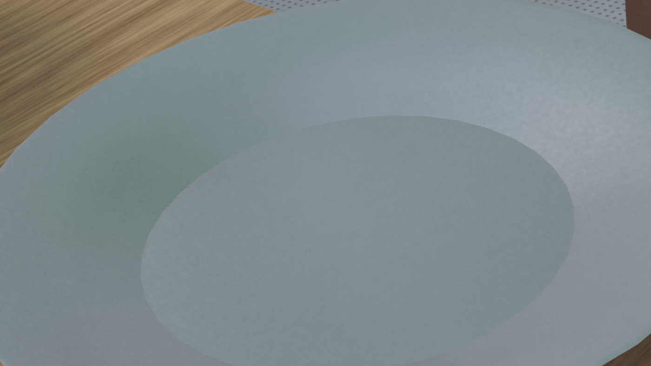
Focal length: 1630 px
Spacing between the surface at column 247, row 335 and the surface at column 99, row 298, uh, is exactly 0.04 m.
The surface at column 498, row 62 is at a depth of 0.45 m.
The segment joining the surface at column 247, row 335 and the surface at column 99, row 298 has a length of 0.04 m.
